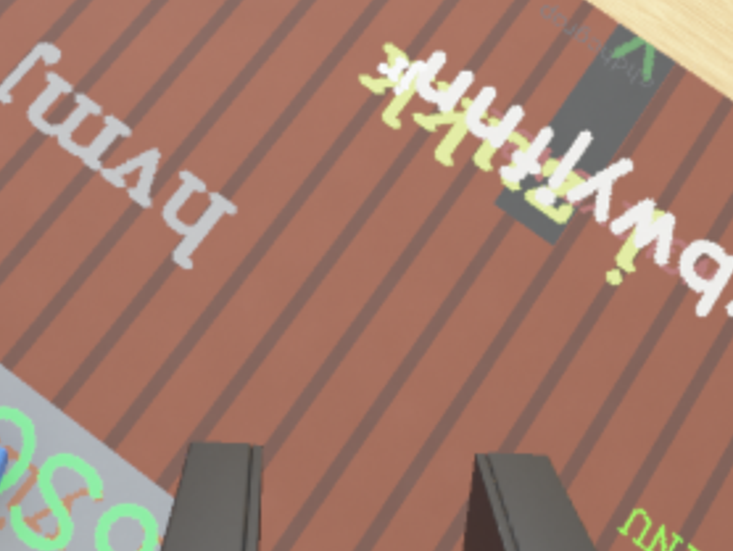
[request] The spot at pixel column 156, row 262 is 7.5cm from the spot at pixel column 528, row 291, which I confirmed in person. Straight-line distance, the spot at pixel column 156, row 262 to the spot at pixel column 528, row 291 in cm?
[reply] 7.5
